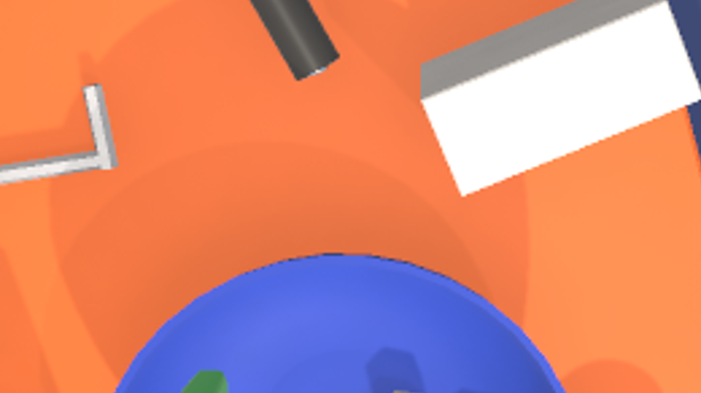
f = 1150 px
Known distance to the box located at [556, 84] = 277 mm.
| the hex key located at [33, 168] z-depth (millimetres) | 348 |
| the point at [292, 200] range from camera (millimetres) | 352 |
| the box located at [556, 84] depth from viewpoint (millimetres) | 277 |
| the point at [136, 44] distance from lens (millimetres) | 342 |
